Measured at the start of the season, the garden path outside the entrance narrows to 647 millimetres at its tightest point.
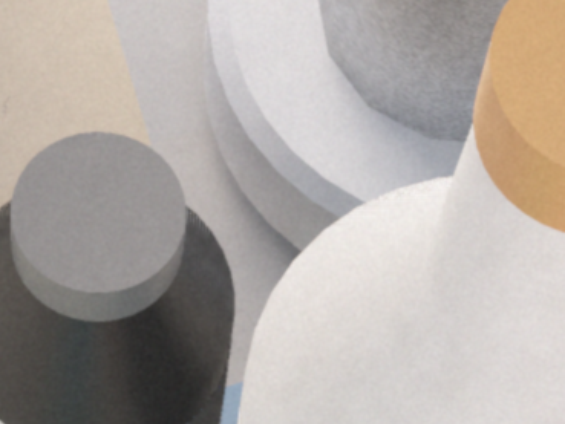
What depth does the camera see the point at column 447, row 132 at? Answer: ~684 millimetres
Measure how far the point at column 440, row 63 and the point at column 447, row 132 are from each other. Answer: ~30 millimetres
